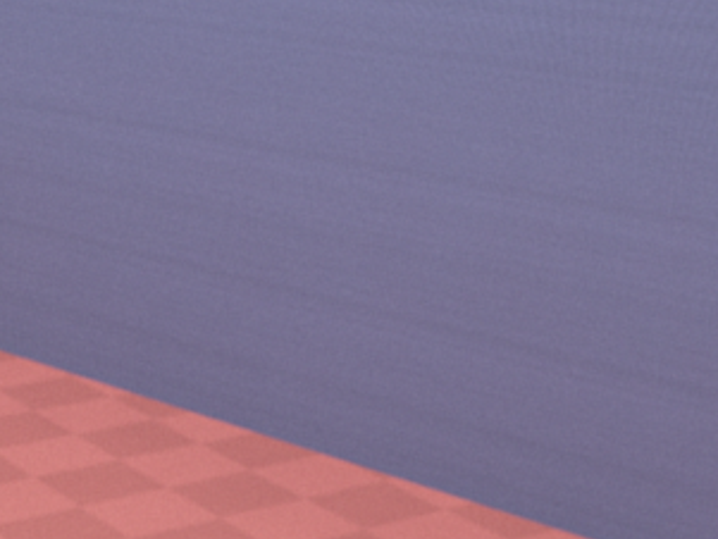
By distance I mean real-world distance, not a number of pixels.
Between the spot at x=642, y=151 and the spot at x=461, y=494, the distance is 8.2 centimeters.
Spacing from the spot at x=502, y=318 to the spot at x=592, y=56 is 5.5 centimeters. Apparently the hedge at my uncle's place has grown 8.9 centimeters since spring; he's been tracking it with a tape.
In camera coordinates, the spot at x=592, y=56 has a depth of 33.5 centimeters.
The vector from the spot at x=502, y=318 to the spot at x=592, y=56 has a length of 5.5 centimeters.
